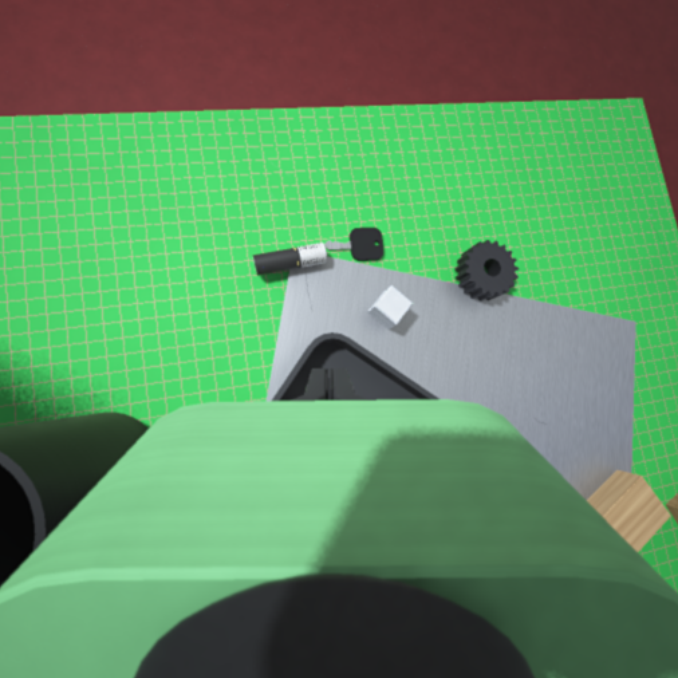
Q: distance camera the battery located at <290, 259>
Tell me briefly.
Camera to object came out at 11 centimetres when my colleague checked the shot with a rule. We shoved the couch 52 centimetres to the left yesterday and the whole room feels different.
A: Depth: 11 centimetres.
